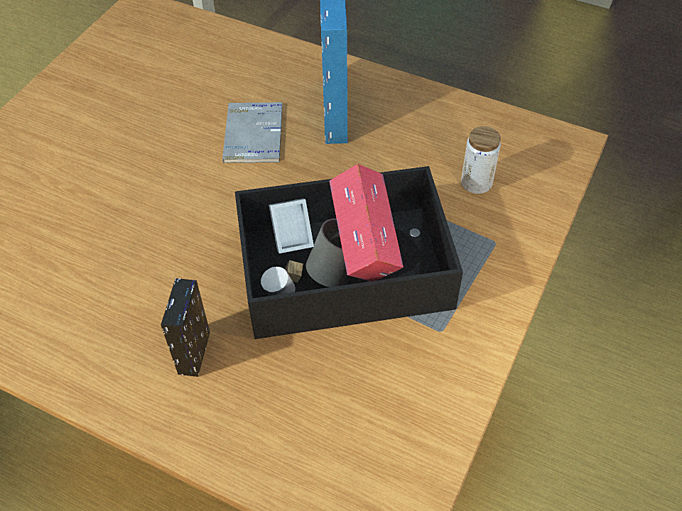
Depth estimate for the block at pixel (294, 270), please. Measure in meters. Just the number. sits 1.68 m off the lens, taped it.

1.68

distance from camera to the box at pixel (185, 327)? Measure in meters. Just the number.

1.46

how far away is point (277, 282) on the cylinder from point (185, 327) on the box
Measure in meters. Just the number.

0.24

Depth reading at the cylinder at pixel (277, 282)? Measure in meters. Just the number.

1.62

